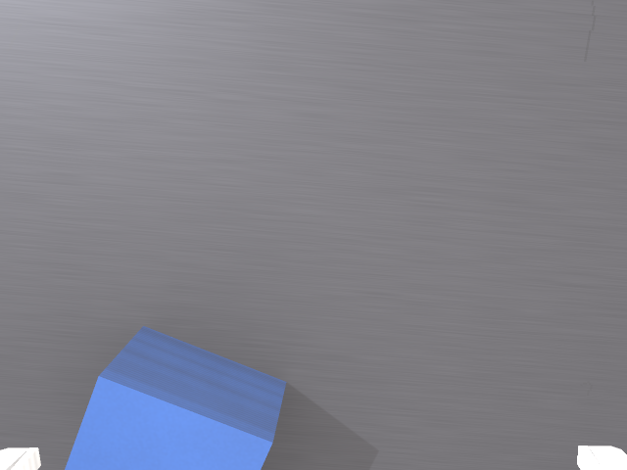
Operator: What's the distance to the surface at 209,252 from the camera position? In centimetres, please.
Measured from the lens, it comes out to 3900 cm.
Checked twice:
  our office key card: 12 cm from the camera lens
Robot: It looks closer to 13.2 cm, so I'd double-check that 3900 cm.
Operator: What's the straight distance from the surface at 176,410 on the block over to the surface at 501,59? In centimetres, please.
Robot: 9.4 cm.
